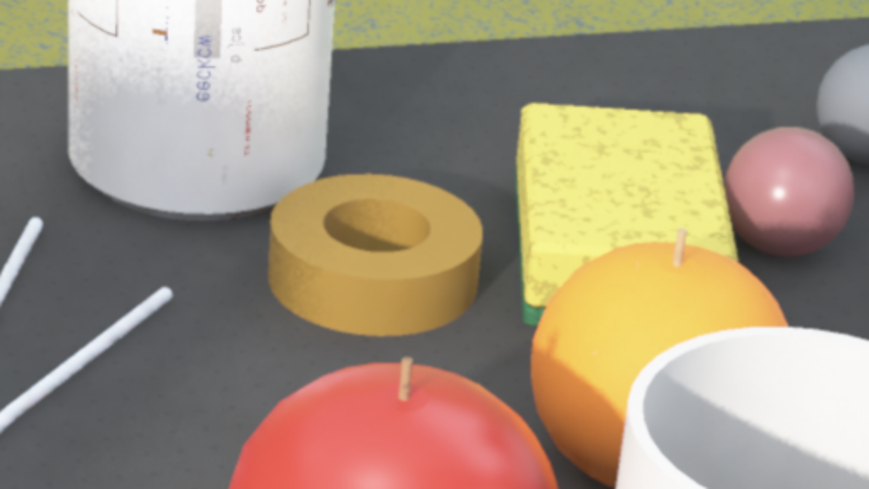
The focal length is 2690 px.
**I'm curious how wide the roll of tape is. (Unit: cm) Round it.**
6 centimeters.

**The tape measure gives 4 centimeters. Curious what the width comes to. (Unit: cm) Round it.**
4 centimeters.

